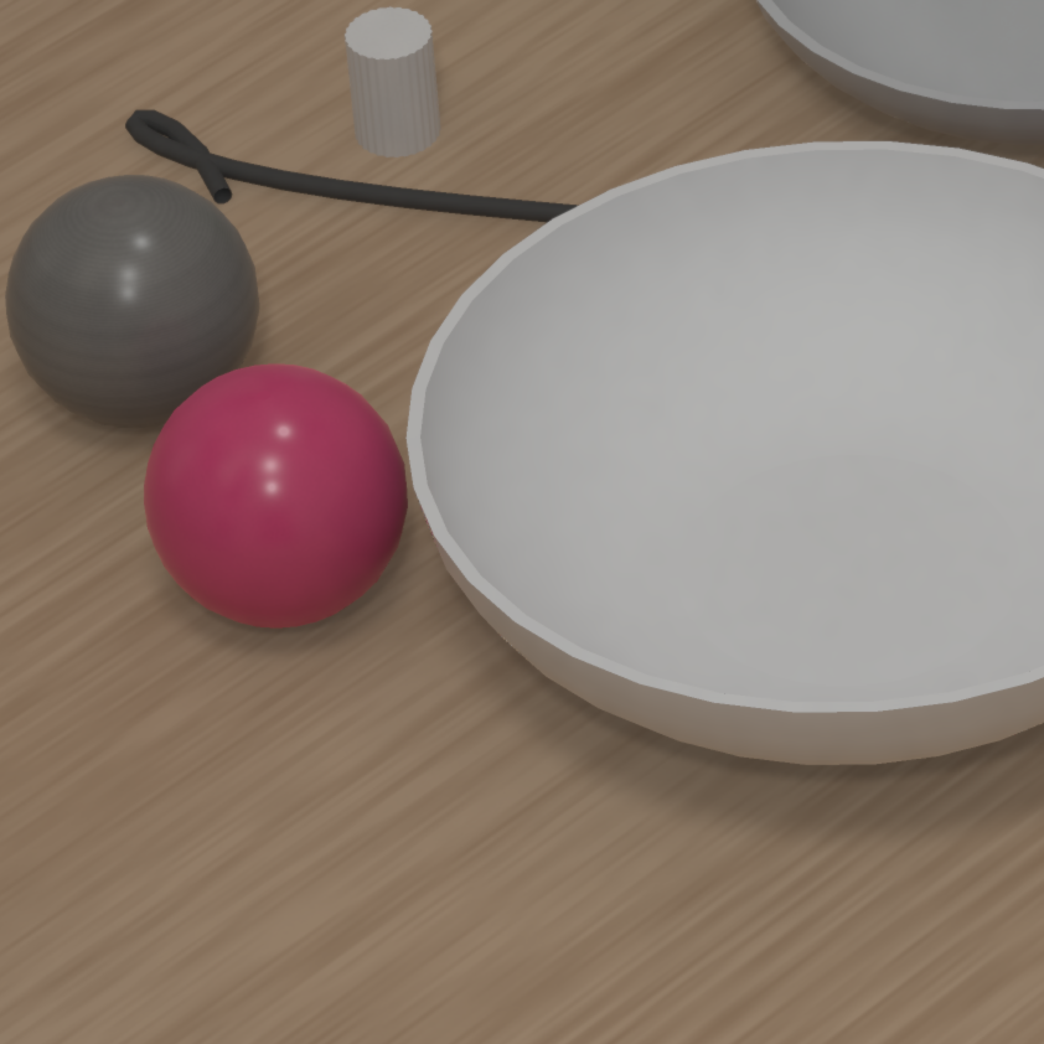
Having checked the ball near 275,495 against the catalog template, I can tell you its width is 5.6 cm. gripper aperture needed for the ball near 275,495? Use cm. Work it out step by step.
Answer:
Physical size = 5.6 cm (from the question)
There's nothing to calculate: the width is 5.6 cm.
